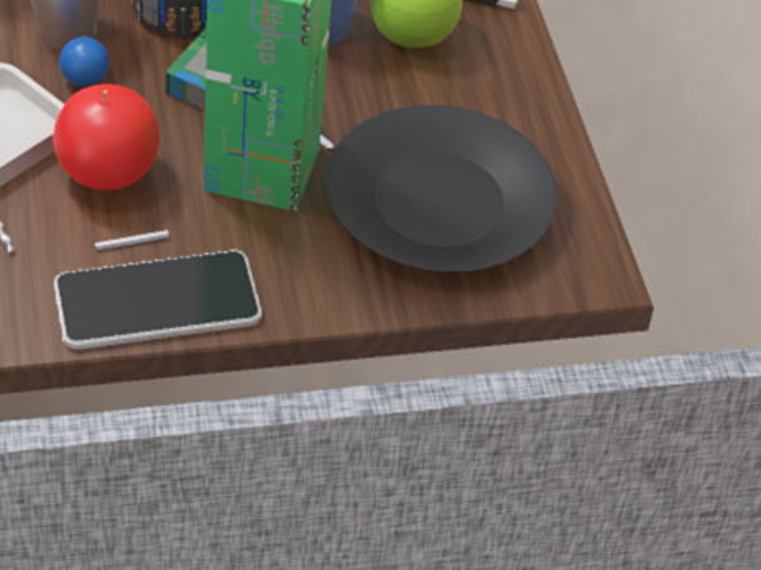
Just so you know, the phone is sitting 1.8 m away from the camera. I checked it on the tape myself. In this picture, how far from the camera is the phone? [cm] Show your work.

Distance from the camera ≈ 180.0 cm (as stated)
No estimate is needed, so the answer is 180.0 cm.
